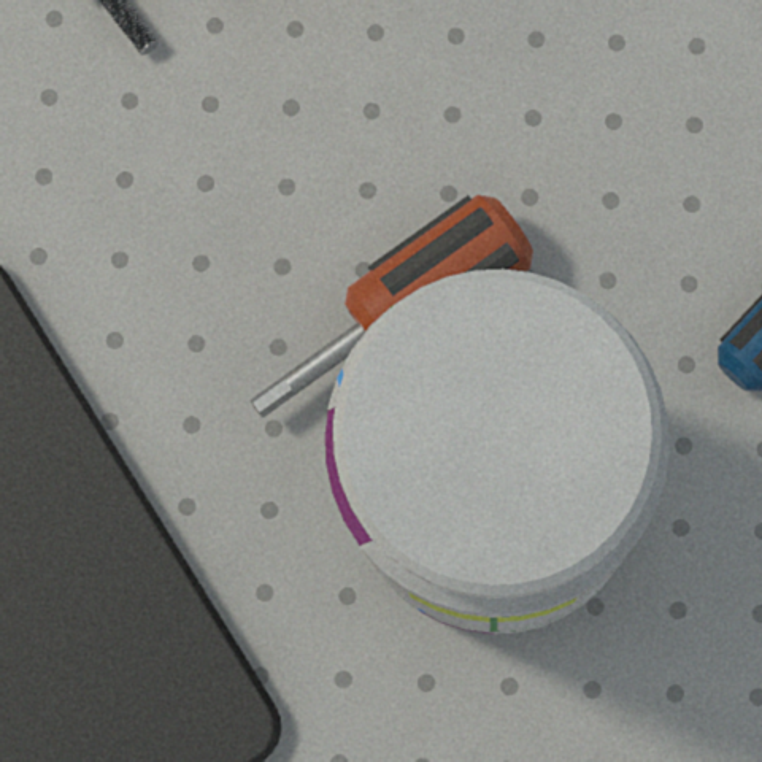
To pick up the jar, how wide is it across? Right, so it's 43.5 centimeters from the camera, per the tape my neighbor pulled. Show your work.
Depth: about 43.5 cm (from the question)
Edges: (357, 344), (630, 549)
Size in the image = sqrt((630 - 357)^2 + (549 - 344)^2) = 341 px
Focal length: about 2640 px
True size = depth * size in the image / focal length = 43.5 * 341 / 2640 = 5.6 cm
